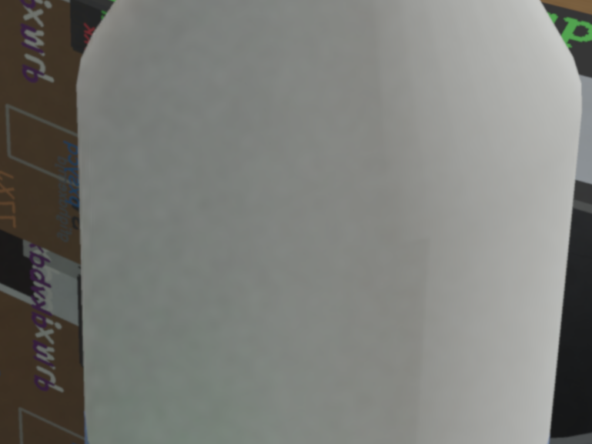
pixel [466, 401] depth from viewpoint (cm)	56.3
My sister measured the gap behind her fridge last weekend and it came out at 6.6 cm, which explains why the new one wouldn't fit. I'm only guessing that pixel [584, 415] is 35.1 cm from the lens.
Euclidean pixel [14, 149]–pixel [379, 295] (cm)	16.2
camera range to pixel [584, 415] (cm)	79.3
